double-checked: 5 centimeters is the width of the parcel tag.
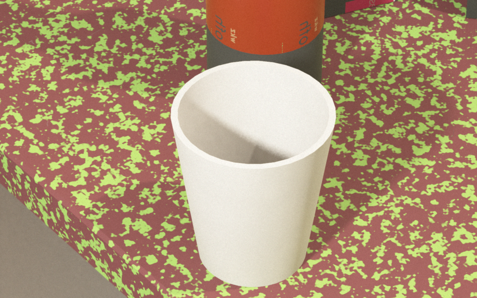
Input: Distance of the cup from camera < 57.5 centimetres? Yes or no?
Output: no
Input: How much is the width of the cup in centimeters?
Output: approximately 6.5 centimetres
